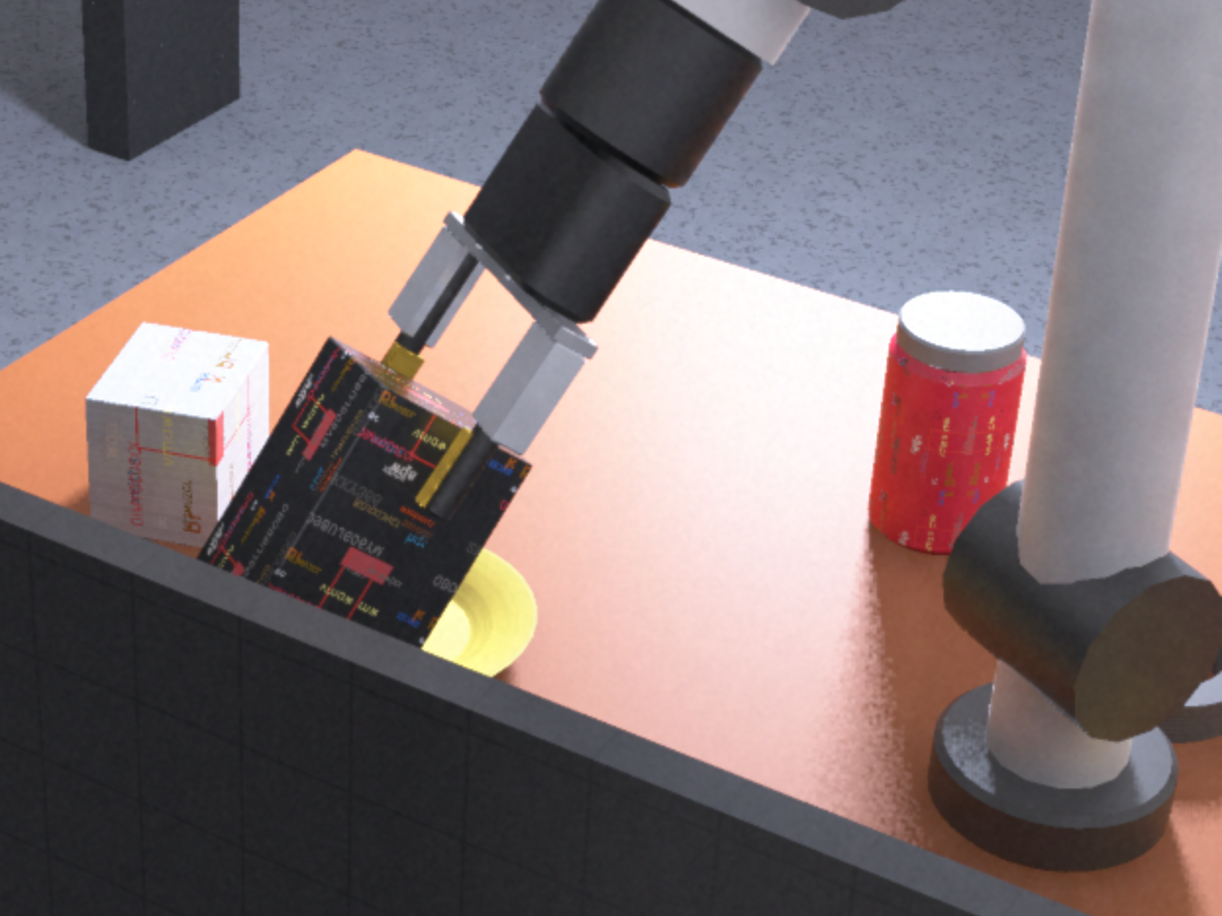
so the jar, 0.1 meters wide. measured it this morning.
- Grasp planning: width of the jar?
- 0.1 meters
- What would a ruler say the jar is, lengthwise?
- Around 0.2 meters
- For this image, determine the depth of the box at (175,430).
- Around 2.02 meters
